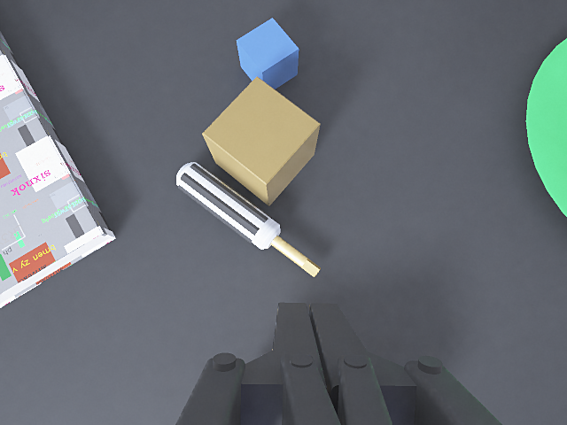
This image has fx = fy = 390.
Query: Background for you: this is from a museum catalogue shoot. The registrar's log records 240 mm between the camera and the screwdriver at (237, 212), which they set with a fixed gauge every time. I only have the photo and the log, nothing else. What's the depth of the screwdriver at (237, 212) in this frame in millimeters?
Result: 240
